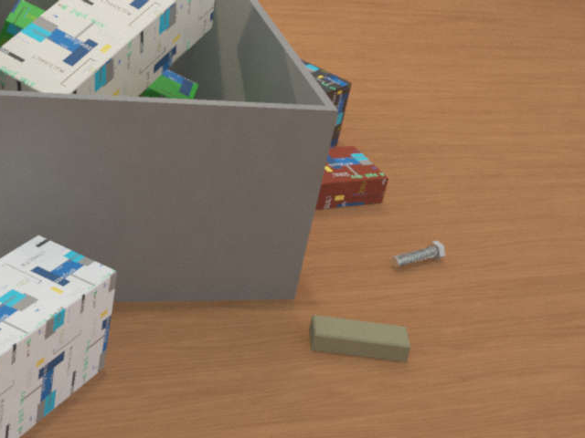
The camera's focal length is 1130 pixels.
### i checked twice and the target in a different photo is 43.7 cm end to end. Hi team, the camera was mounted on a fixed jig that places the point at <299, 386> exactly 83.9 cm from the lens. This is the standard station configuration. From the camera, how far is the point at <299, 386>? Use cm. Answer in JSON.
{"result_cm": 83.9}

